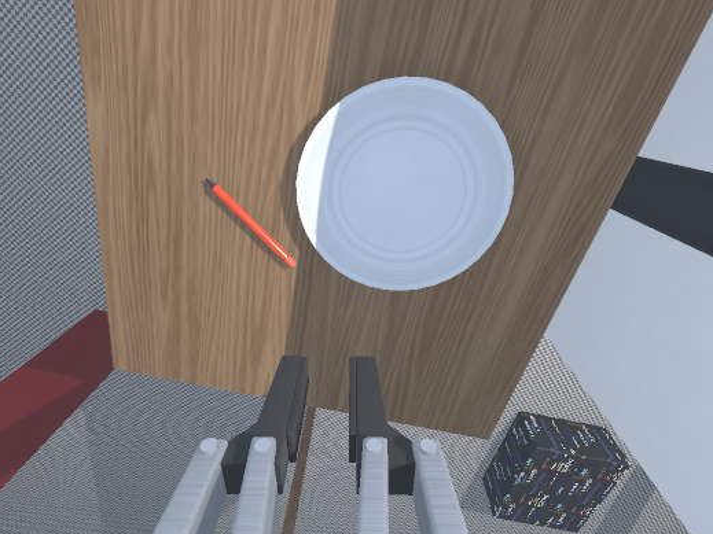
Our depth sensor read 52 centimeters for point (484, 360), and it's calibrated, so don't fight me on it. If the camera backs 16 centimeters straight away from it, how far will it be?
68 centimeters.
